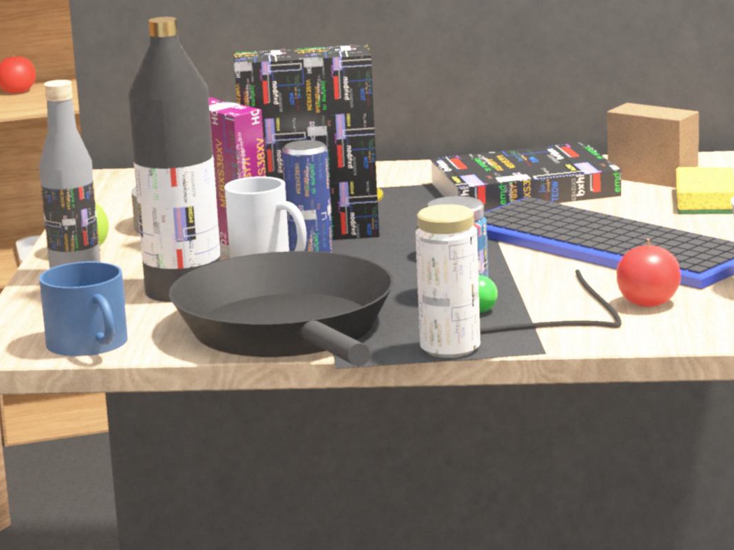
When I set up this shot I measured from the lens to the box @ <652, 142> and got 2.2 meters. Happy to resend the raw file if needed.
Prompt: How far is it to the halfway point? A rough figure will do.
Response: 1.1 meters

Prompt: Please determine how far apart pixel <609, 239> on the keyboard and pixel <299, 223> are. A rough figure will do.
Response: ~0.3 meters

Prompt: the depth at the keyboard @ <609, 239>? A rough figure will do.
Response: ~2 meters

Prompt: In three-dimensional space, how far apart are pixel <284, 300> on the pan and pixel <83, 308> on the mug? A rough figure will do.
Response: ~0.2 meters

